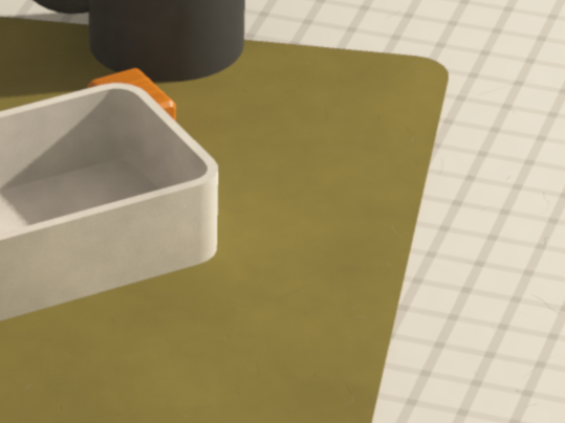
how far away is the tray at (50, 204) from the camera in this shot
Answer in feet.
5.8 ft

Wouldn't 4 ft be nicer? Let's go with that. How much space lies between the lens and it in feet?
5.8 ft

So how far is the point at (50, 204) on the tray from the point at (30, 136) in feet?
0.1 ft

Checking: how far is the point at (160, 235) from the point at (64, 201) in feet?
0.2 ft

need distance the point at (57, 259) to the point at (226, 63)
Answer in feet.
0.7 ft

